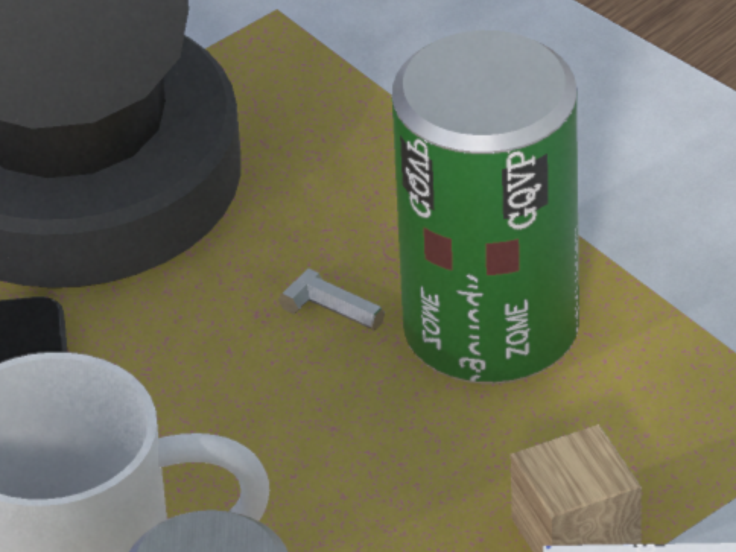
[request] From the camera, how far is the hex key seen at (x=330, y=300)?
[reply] 167 cm
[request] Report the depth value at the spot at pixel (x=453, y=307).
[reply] 162 cm
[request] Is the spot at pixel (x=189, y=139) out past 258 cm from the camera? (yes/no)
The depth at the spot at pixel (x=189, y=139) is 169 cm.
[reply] no
